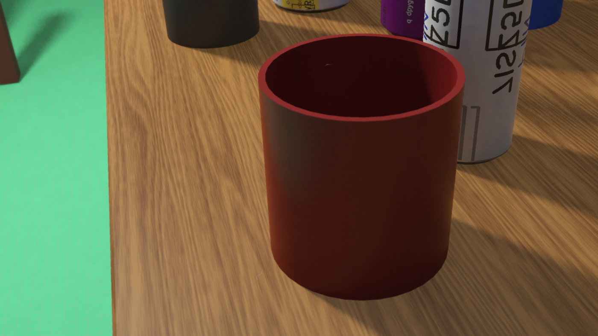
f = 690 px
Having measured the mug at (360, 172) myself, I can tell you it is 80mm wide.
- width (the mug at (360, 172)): 80mm
